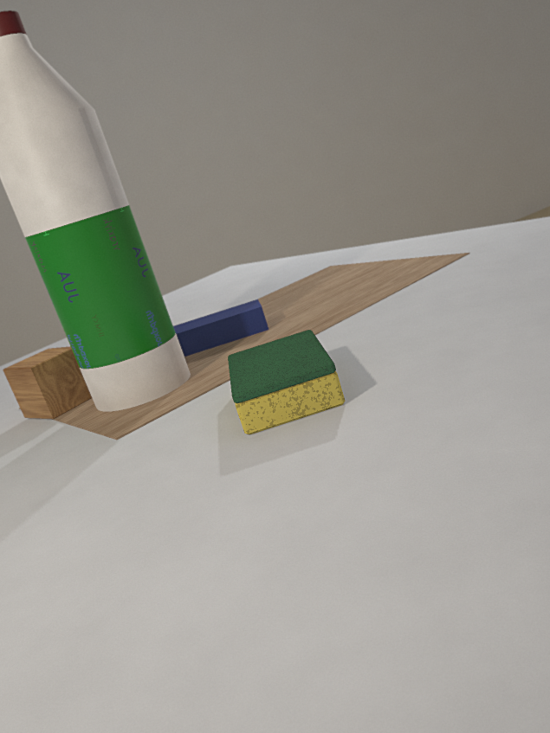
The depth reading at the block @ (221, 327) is 26.8 in.
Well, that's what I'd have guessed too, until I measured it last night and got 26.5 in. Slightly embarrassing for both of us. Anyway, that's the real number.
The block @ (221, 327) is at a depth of 26.5 in.
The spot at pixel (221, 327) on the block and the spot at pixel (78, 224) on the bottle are 7.6 in apart.
